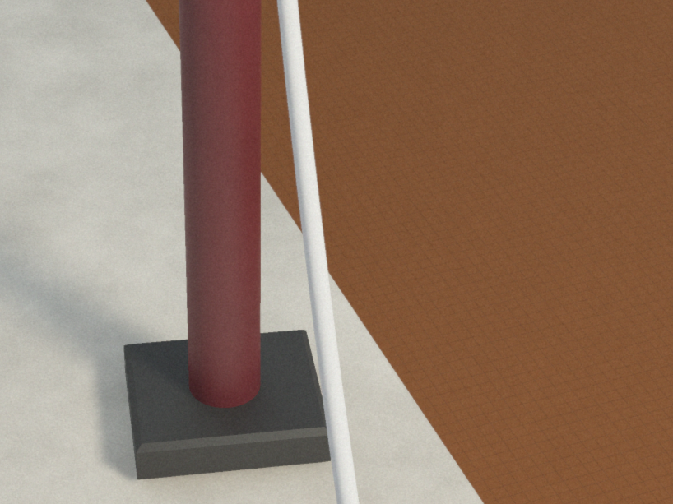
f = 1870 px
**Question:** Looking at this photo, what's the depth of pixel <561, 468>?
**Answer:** roughly 169.2 cm

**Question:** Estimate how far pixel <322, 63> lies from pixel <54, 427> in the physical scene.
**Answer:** roughly 167.7 cm

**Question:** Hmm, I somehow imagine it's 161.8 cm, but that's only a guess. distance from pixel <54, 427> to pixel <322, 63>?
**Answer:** roughly 167.7 cm

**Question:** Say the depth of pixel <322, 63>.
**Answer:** roughly 225.8 cm

